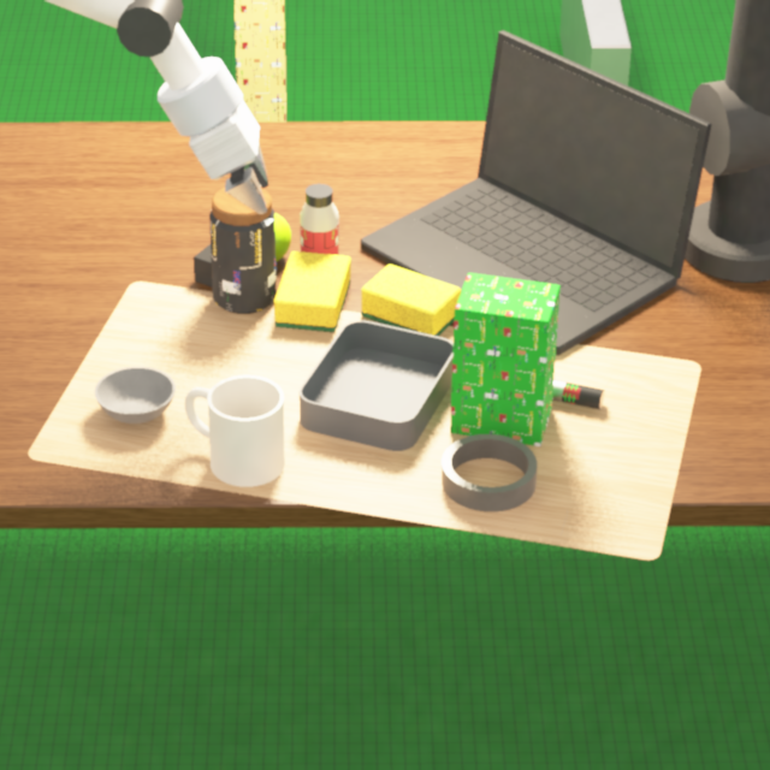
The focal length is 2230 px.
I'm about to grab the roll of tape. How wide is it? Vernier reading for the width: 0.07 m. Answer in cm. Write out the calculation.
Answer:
Physical size = 7.0 cm (as stated)
So the width is 7.0 cm.
